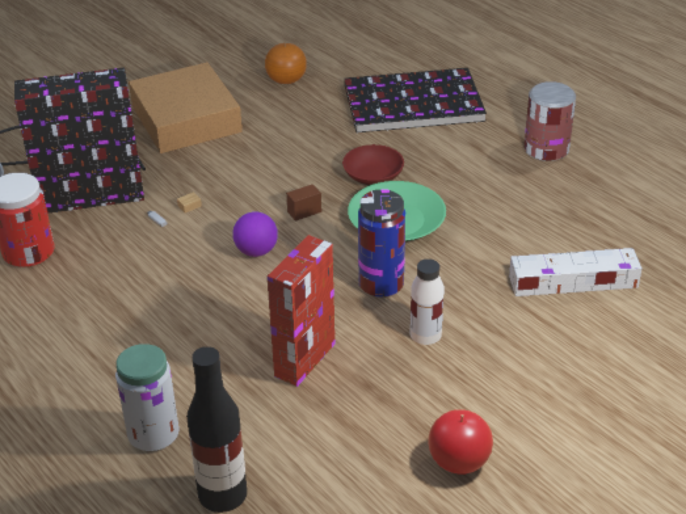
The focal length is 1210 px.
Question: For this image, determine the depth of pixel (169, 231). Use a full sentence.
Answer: Pixel (169, 231) has a depth from the camera of 6.1 ft.

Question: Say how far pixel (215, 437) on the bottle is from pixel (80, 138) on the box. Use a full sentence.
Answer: Measured in 3D, the distance from pixel (215, 437) on the bottle to pixel (80, 138) on the box is 2.1 ft.

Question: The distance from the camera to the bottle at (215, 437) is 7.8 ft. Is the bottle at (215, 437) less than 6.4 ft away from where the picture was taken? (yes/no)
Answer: No

